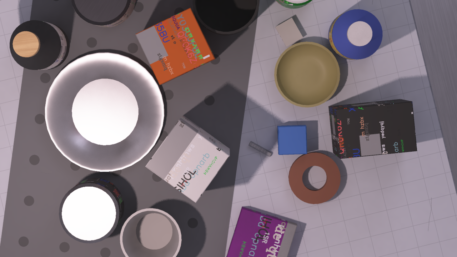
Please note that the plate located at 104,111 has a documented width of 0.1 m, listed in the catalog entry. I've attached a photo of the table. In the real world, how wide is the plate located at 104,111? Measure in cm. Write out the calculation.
Actual span = 10.0 cm (as stated)
So the width is 10.0 cm.
